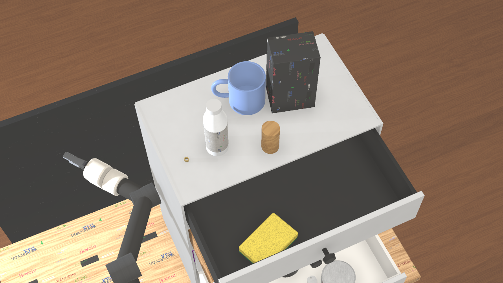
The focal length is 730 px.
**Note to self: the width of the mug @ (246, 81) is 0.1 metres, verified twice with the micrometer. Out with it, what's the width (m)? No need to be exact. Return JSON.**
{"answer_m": 0.1}

